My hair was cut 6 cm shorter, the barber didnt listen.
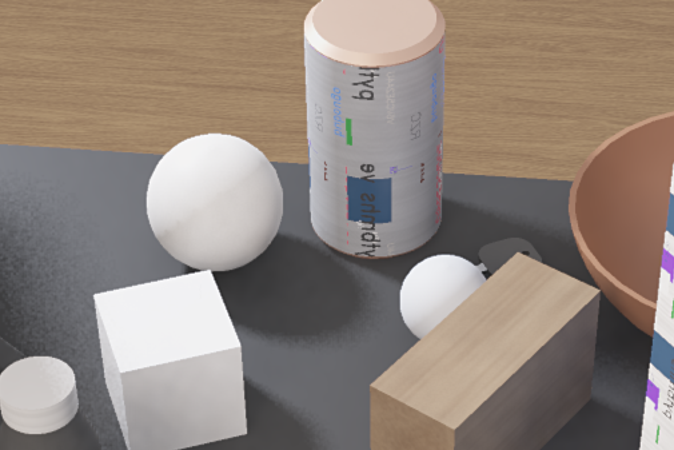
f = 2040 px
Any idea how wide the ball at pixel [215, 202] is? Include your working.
Depth: about 98.2 cm
Opposite edges: (147, 202), (282, 202)
Span in the image = 282 - 147 = 135 px
Physical span = depth * span in the image / focal length = 98.2 * 135 / 2040 = 6.5 cm
